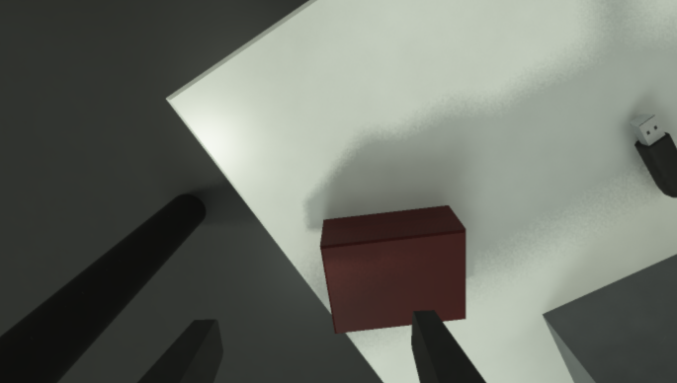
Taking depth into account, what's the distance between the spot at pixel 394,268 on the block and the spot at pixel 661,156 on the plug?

5.3 in

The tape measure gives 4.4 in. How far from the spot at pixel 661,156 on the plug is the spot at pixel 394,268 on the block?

4.4 in

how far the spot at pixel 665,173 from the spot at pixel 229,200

29.5 in

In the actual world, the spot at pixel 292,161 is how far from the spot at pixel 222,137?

1.1 in

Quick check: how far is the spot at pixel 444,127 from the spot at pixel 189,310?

35.8 in

